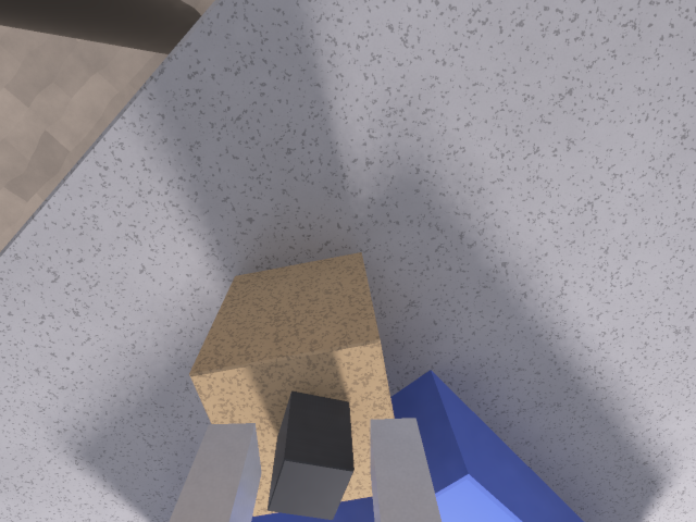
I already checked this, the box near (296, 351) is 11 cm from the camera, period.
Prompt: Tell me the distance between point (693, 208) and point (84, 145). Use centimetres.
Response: 76.8

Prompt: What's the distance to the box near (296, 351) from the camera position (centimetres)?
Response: 11

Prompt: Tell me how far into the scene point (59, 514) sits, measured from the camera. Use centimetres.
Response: 22.1

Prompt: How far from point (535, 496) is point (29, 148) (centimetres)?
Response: 81.5

